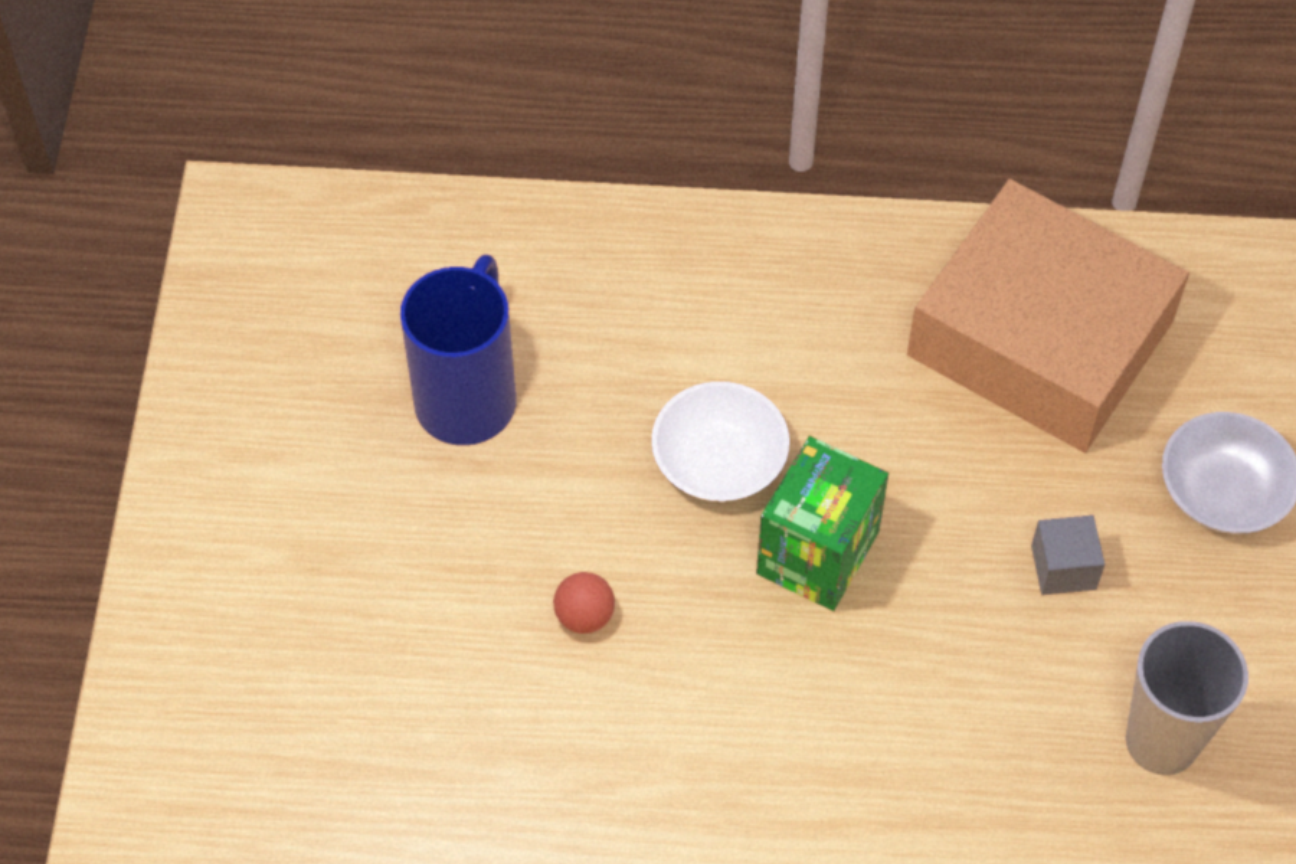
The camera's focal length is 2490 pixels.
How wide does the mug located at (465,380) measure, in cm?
7 cm or so.
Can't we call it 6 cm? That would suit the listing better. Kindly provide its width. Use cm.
Somewhere near 7 cm.
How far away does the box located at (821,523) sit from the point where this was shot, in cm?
It's roughly 156 cm from the lens.
